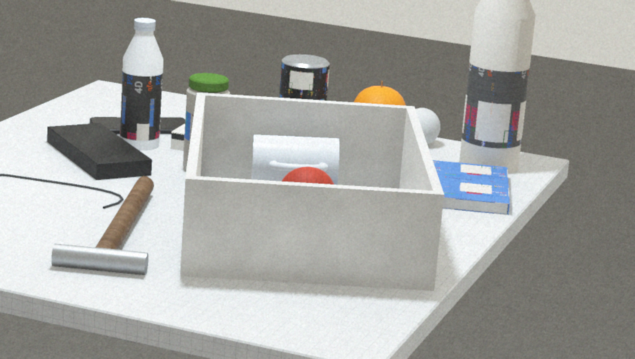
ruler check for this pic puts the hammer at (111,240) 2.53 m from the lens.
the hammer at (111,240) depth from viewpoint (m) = 2.53
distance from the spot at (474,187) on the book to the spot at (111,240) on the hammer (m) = 0.72
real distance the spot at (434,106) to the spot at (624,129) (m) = 0.81
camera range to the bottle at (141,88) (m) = 3.05
